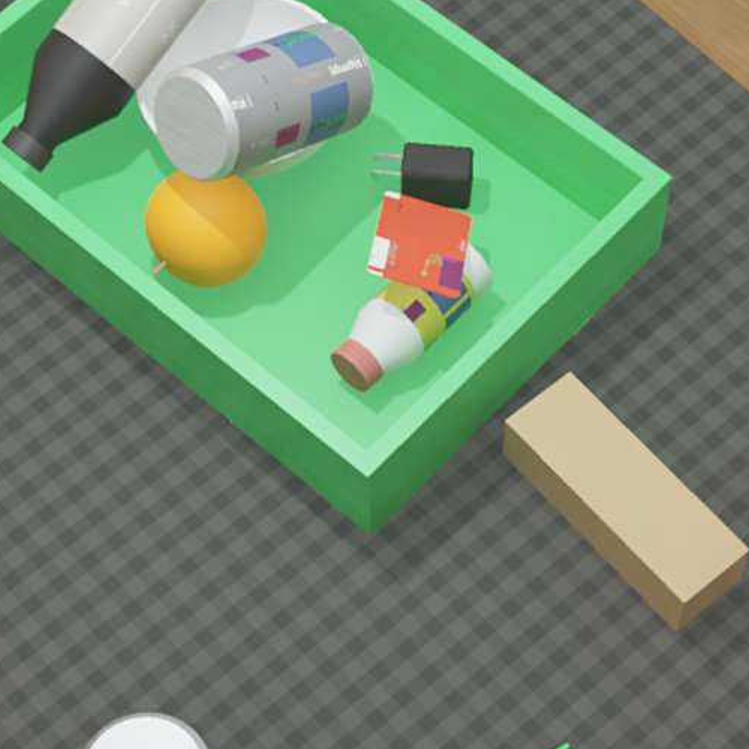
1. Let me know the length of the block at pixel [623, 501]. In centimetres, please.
15.2 cm
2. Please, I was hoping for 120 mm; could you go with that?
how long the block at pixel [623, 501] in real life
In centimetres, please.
15.2 cm
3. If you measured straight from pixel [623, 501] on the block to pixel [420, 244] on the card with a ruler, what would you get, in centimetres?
19.3 cm
